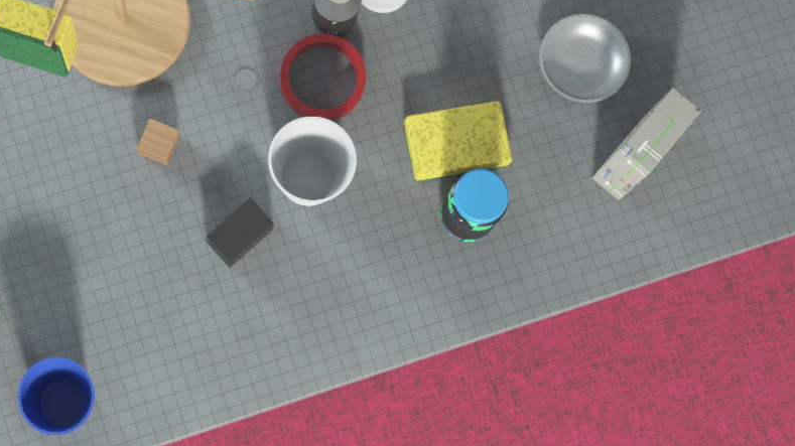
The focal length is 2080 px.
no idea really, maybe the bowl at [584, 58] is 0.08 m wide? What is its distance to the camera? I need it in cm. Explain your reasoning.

Actual size ≈ 9.8 cm
Edge pixels: (539, 58), (630, 58)
Size in the image = 630 - 539 = 91 px
Distance from the camera = focal length · actual size / size in the image = 2080 · 9.8 / 91 = 224.0 cm
